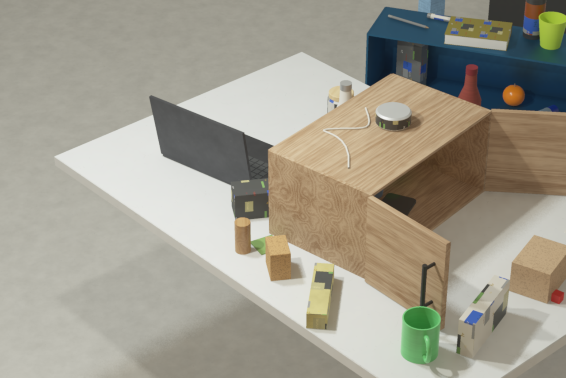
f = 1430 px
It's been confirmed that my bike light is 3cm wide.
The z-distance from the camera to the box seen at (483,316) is 299cm.
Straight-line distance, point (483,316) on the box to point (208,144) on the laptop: 89cm.
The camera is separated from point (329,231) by 325cm.
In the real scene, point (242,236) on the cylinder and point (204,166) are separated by 36cm, point to point.
